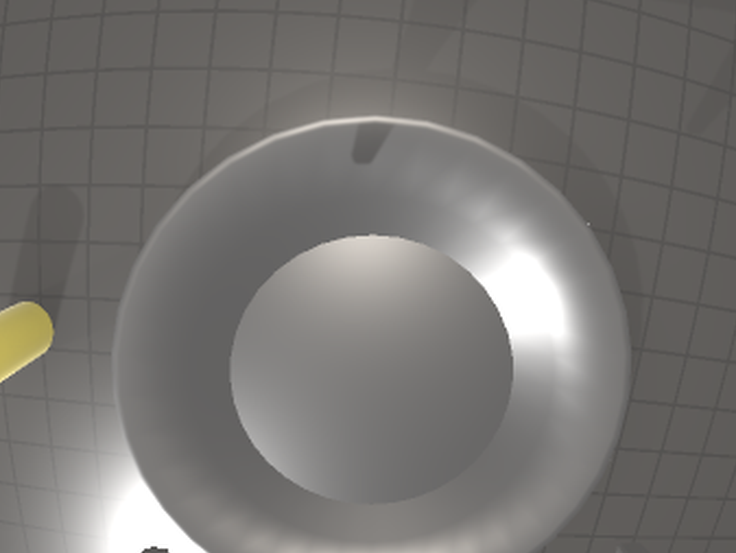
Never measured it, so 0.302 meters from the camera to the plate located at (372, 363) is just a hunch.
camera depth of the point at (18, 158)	0.212 meters
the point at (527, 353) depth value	0.22 meters
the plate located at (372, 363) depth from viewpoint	0.222 meters
